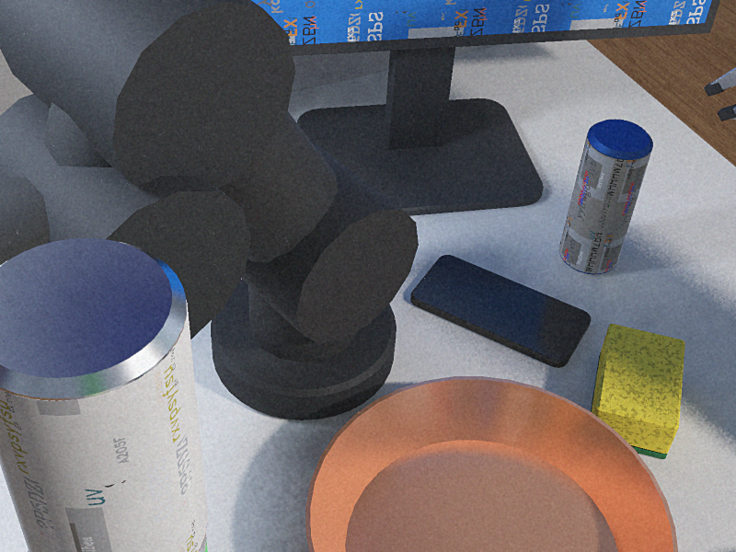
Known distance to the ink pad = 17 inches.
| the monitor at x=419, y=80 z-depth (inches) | 37 |
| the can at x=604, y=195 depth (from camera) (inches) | 33 |
